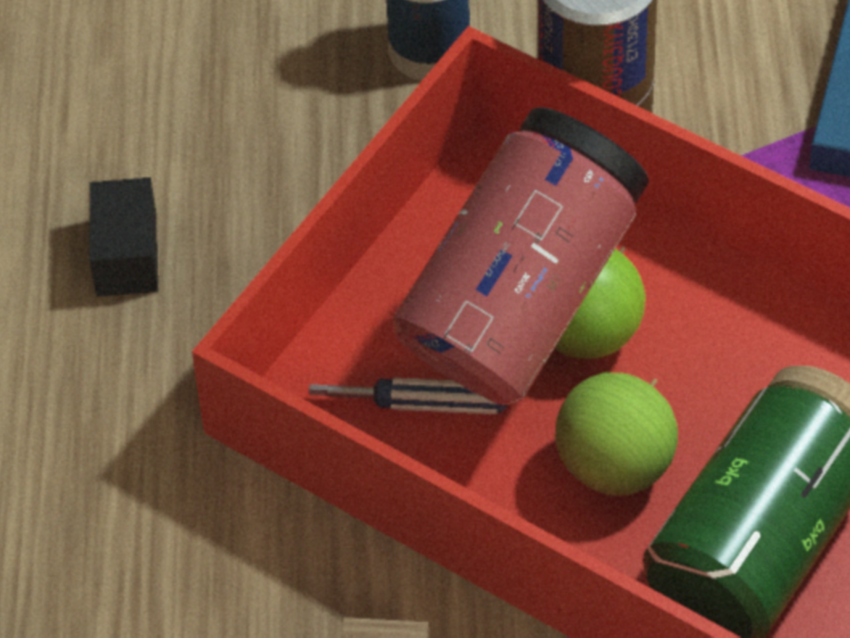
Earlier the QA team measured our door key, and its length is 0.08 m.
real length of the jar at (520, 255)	0.15 m.
